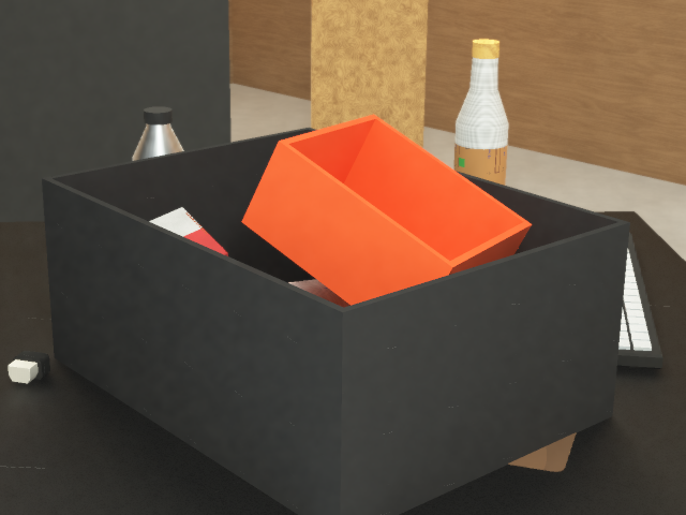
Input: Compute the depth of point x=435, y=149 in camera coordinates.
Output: 426.9 cm
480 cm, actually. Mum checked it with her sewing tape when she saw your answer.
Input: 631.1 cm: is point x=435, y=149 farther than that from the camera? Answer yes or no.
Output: no
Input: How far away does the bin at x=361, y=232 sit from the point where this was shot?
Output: 104.1 cm
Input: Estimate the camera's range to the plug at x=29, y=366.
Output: 124.1 cm
